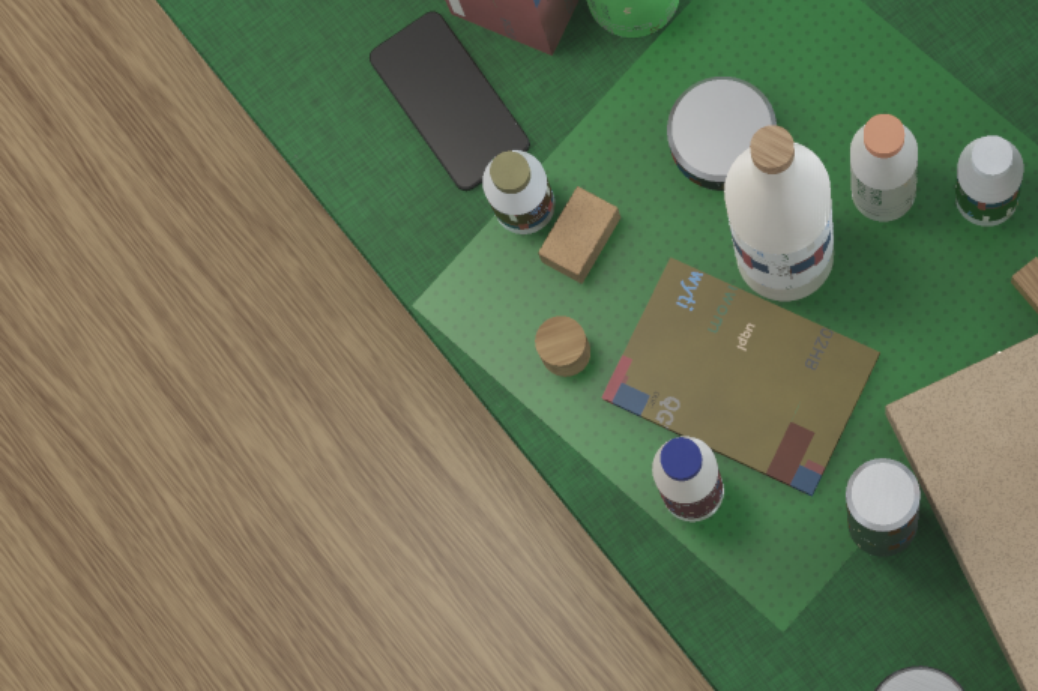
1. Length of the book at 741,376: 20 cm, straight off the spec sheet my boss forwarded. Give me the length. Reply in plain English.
The longest visible dimension of the book at 741,376 is 20 cm.
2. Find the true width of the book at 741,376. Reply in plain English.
The true width of the book at 741,376 is 13 cm.
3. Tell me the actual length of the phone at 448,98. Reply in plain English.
Along its longest axis, the phone at 448,98 measures 15 cm.
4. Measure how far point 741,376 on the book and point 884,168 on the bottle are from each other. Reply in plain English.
The distance from point 741,376 on the book to point 884,168 on the bottle is 23 cm.
